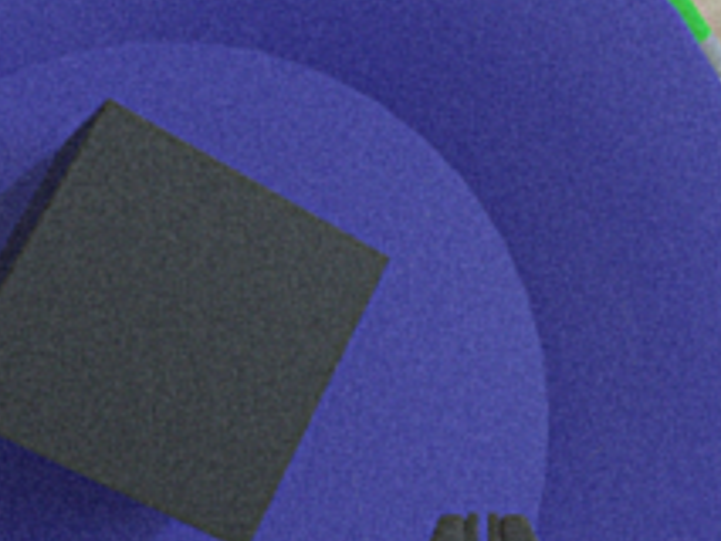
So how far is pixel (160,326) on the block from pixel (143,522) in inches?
Somewhere around 2.1 in.
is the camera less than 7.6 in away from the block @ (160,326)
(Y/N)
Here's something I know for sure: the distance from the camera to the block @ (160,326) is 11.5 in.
N
